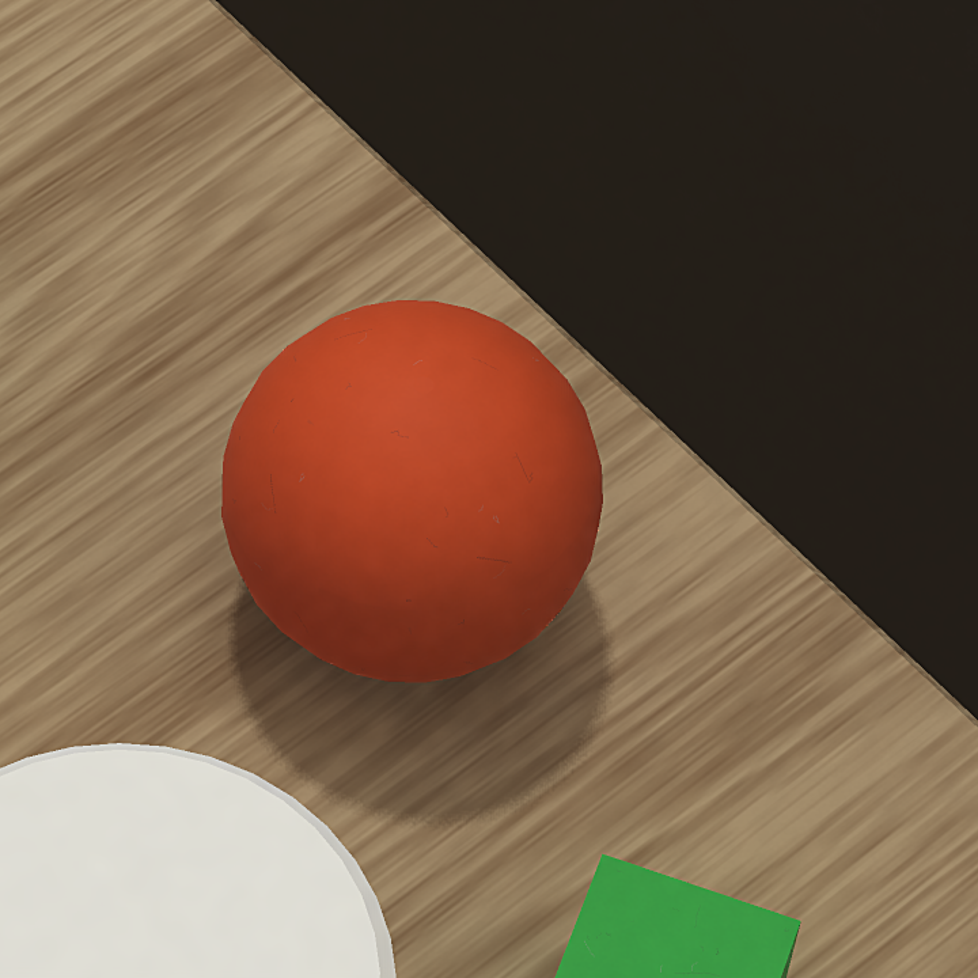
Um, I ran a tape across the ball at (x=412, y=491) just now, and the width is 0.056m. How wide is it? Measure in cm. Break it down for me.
Real size = 5.6 cm (as stated)
Answer: 5.6 cm
